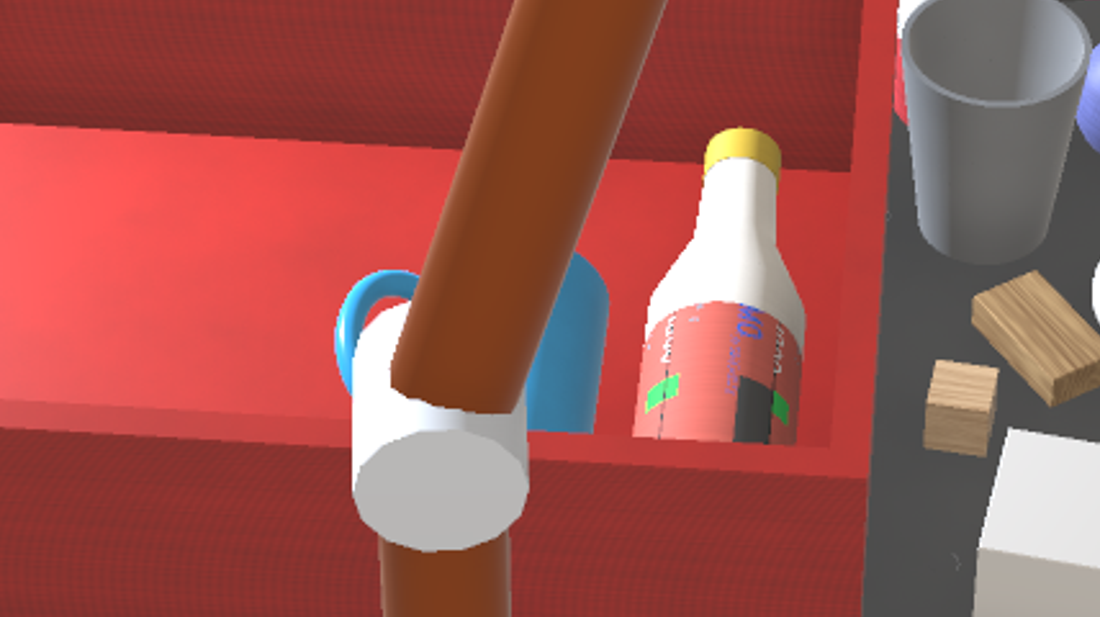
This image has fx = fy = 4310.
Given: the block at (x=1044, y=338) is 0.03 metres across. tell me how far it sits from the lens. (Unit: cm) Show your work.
Physical size ~ 3.0 cm (your figure)
Edges: (1015, 366), (1072, 310)
Apparent size = sqrt((1072 - 1015)**2 + (366 - 310)**2) = 80 px
Distance = focal length * physical size / apparent size = 4310 * 3.0 / 80 = 161.6 cm
